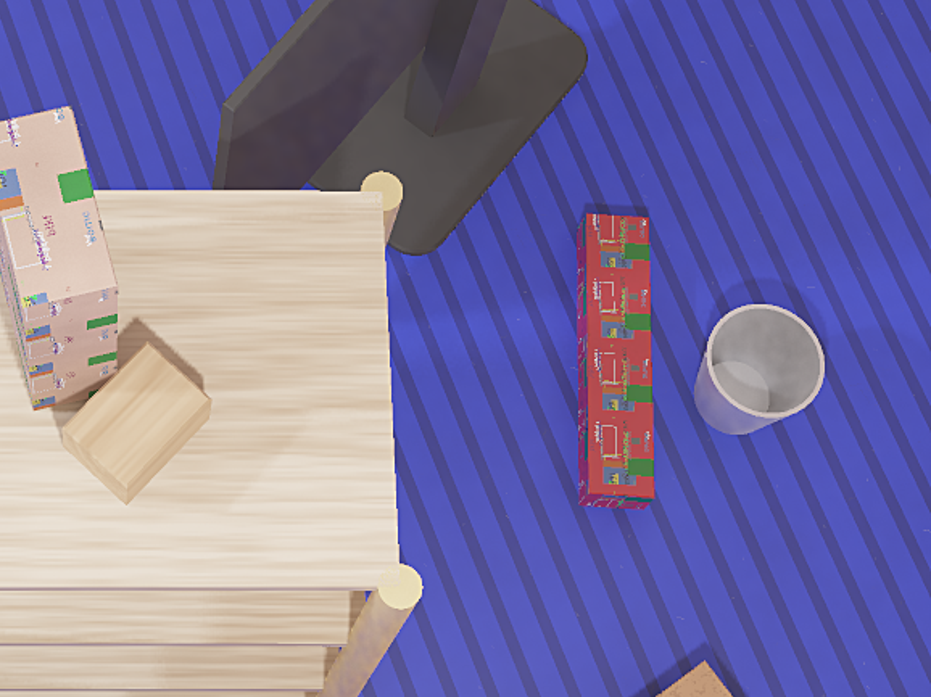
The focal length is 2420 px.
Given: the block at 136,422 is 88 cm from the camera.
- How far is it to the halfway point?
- 44 cm
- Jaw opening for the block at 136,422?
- About 4.9 cm
